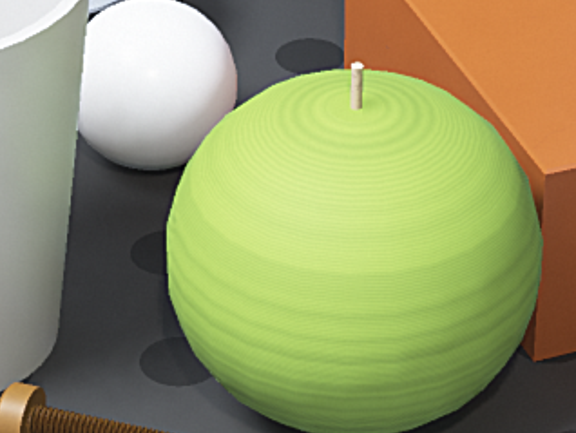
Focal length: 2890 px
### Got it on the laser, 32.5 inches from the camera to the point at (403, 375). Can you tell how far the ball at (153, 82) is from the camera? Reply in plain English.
37.7 inches.

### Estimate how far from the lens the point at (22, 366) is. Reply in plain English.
The camera is 35.4 inches from the point at (22, 366).

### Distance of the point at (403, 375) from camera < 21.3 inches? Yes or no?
no

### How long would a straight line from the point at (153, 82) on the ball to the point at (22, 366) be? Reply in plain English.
4.5 inches

